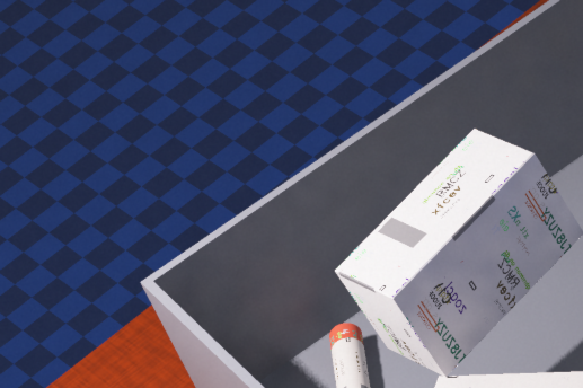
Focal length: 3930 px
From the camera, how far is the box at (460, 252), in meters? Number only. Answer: 2.32
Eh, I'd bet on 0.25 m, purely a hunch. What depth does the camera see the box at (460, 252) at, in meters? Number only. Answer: 2.32
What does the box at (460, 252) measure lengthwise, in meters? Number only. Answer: 0.14
